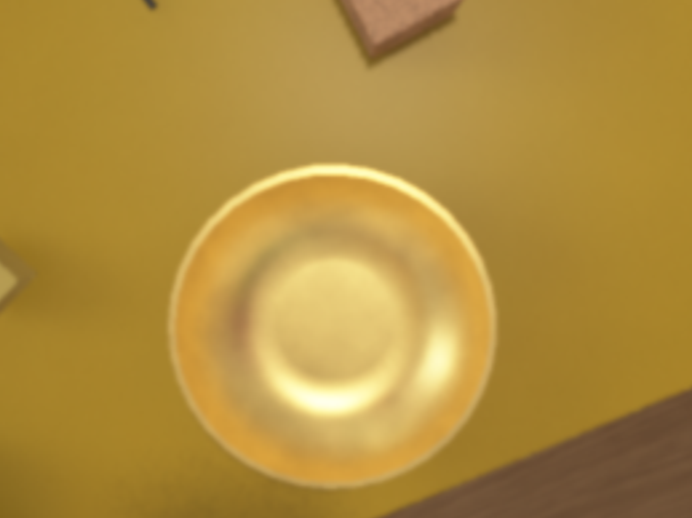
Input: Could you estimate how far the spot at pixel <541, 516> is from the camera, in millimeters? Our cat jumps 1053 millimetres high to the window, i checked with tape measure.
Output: 1263
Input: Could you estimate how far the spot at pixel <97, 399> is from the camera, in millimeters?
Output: 451
